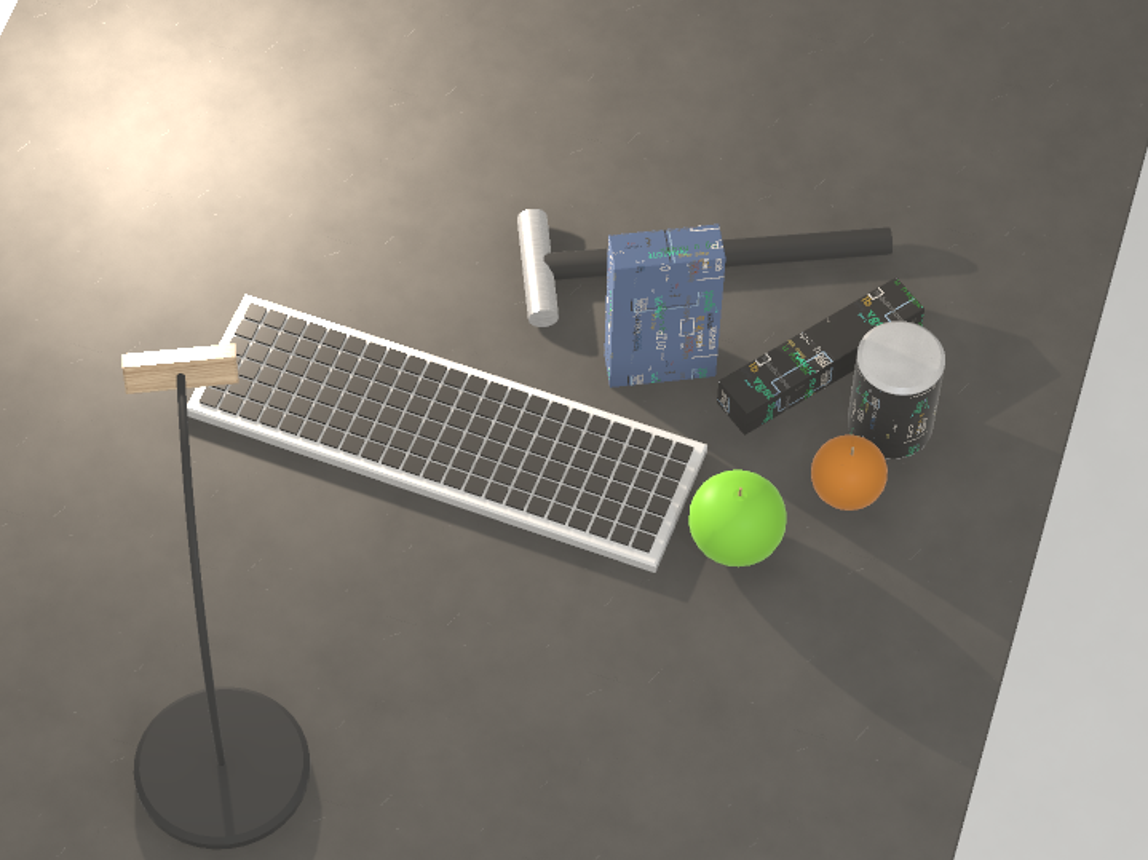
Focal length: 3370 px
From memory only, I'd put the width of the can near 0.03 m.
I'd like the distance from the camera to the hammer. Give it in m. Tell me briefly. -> Its depth is about 2.99 m.
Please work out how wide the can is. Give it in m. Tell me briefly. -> roughly 0.07 m
